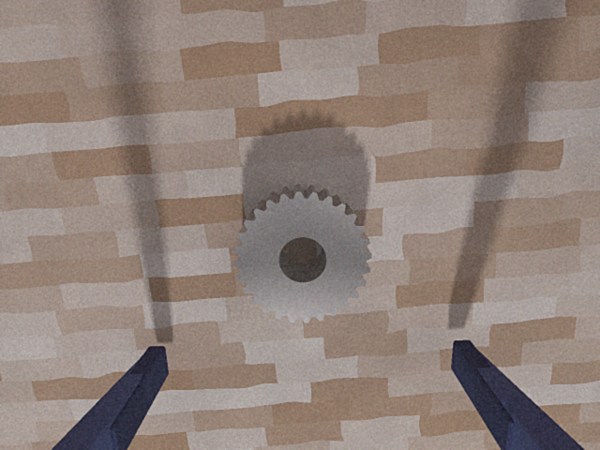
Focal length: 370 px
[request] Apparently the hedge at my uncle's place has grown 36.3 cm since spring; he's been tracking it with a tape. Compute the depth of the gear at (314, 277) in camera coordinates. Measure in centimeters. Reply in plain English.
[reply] 11.8 cm.
